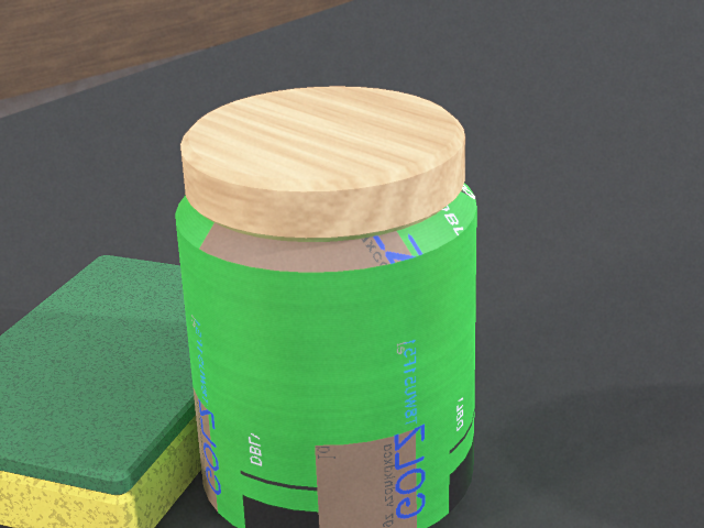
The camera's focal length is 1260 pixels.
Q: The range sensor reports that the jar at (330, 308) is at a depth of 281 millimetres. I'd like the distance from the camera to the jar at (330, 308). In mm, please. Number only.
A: 281
